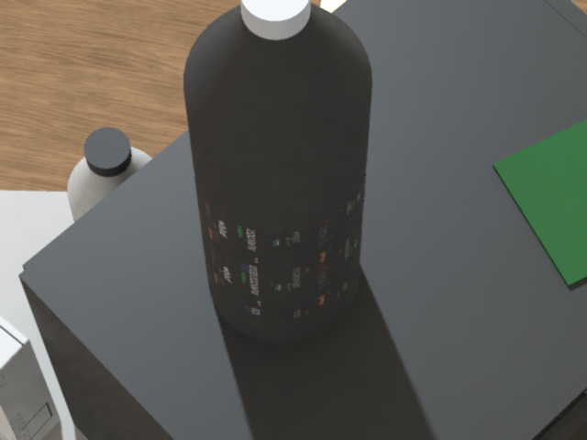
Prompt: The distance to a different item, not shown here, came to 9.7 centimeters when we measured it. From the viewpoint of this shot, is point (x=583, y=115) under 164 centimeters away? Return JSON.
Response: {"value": true}

